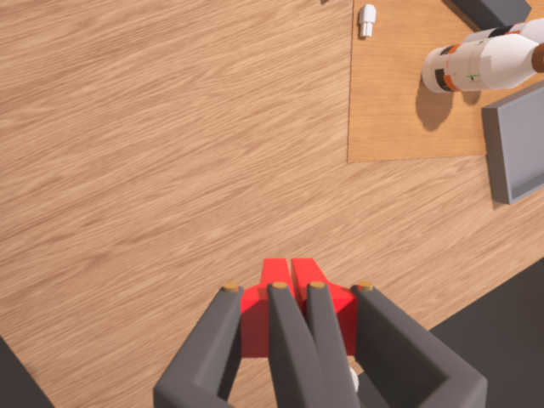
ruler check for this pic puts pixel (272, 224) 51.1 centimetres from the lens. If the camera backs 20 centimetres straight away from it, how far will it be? 71.1 centimetres
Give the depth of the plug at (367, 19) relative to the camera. About 47.5 centimetres
